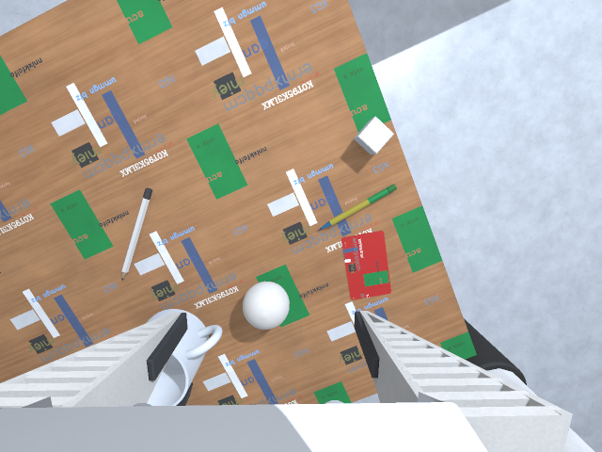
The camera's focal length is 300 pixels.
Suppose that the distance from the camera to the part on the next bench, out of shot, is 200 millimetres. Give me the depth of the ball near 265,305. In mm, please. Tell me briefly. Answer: 334 millimetres or so.
